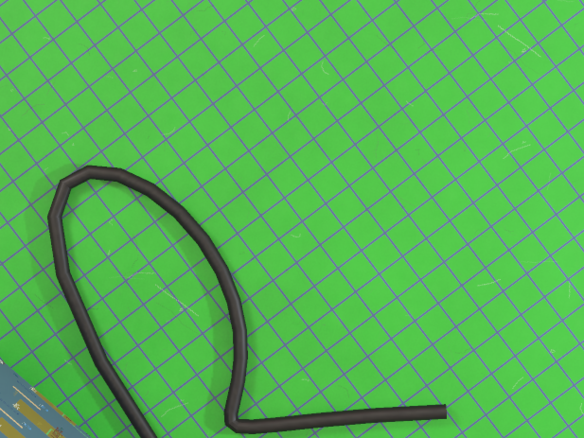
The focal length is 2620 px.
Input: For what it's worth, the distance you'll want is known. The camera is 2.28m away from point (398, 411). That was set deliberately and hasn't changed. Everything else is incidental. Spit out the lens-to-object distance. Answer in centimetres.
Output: 228
